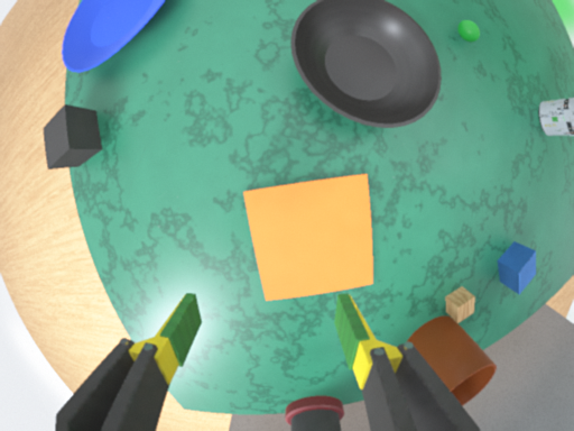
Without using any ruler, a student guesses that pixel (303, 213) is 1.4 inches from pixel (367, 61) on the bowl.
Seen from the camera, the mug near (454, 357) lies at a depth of 6.2 inches.
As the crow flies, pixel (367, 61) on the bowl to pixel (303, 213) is 5.9 inches.
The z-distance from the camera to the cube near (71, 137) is 5.3 inches.
